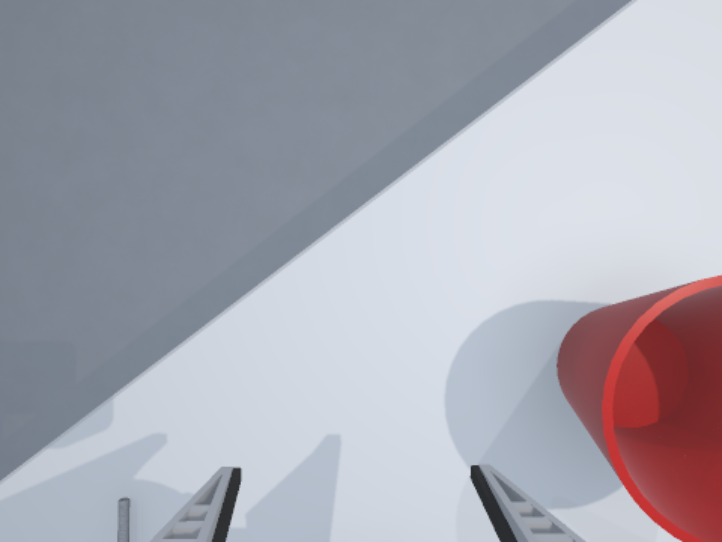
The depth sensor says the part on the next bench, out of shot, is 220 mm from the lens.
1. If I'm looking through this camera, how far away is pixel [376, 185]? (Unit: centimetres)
94.5 cm.
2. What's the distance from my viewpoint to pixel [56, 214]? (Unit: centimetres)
99.3 cm.
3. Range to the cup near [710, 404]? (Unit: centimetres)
22 cm.
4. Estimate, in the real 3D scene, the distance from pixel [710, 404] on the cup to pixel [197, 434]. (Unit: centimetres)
23.1 cm.
